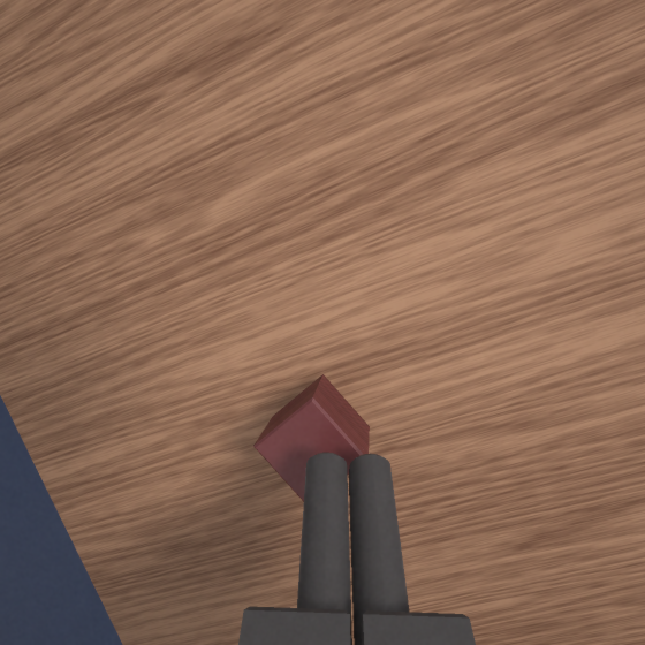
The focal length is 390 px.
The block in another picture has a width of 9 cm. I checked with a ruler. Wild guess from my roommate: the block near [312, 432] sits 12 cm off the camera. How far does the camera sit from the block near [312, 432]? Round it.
13 cm
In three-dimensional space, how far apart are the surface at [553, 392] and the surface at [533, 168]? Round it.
8 cm
